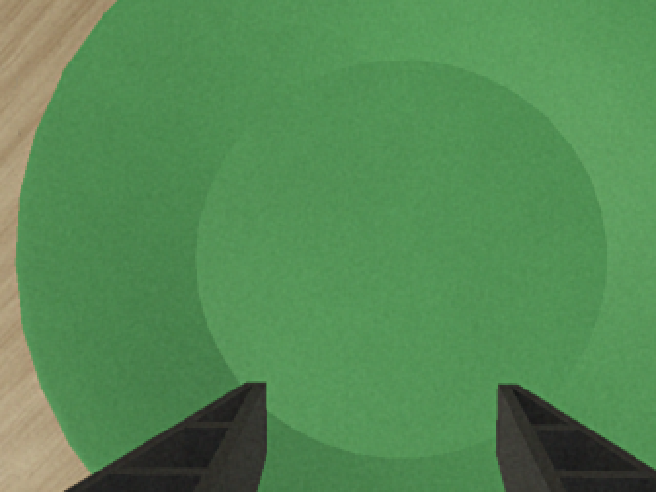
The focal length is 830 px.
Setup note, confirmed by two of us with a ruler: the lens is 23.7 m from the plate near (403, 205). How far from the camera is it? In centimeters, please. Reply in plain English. That 23.7 m doesn't fit this picture. I'd estimate 23.7 cm.
